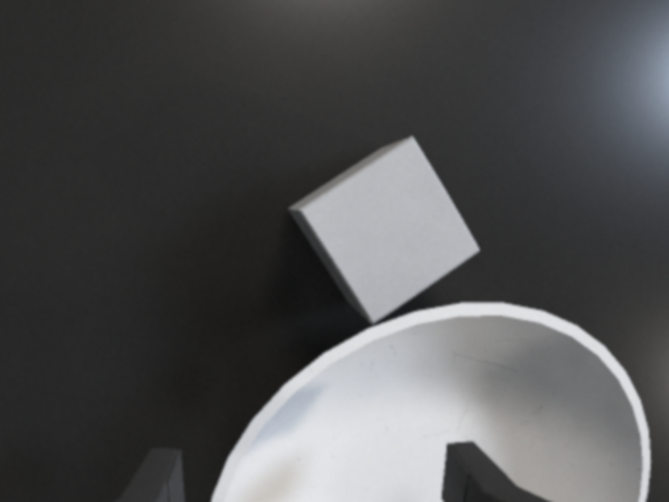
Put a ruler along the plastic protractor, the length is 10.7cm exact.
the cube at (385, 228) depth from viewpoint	13.4cm
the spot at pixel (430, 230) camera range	13.6cm
